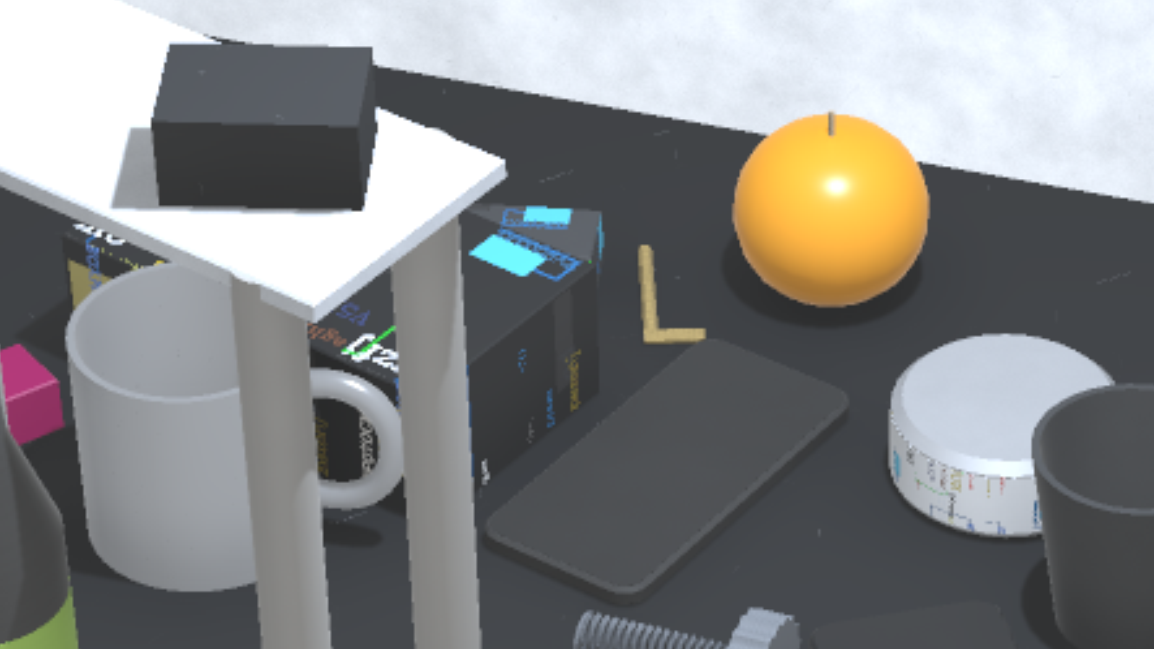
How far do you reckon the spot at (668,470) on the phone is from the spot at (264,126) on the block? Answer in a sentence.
The straight-line distance between the spot at (668,470) on the phone and the spot at (264,126) on the block is 1.2 feet.
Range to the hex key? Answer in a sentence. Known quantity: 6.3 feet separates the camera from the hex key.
Measured from the camera, the hex key is 6.3 feet away.
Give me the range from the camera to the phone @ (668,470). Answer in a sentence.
The camera sees the phone @ (668,470) at a depth of 6 feet.
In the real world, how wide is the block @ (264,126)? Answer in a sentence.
The width across the block @ (264,126) works out to 0.2 feet.
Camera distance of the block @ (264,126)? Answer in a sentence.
Measured from the camera, the block @ (264,126) is 4.9 feet away.
